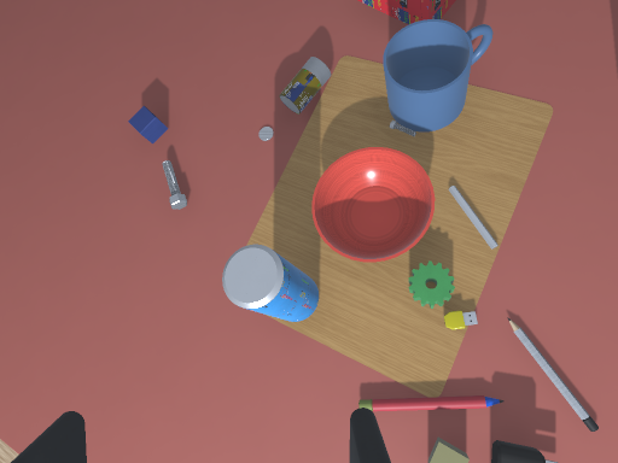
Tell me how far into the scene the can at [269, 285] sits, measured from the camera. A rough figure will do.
about 13 inches
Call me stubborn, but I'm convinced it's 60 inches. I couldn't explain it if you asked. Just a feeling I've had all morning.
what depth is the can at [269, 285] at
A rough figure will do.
about 13 inches
